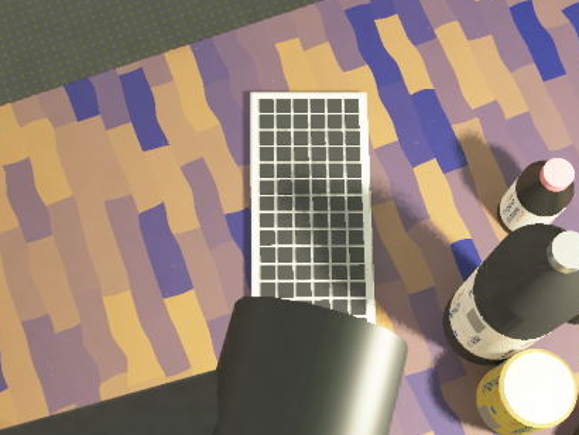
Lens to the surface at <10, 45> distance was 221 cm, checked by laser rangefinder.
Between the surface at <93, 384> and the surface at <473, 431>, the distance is 42.7 cm.
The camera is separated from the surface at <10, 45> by 221 cm.
